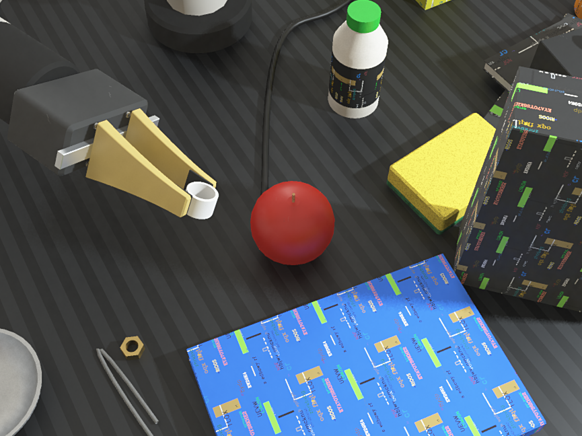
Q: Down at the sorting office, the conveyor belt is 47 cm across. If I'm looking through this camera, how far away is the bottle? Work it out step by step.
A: Actual size ≈ 4.9 cm
Edges: (332, 54), (384, 63)
Size in the image = sqrt((384 - 332)^2 + (63 - 54)^2) = 53 px
Focal length ≈ 760 px
Distance from the camera = focal length * actual size / size in the image = 760 * 4.9 / 53 = 70.3 cm
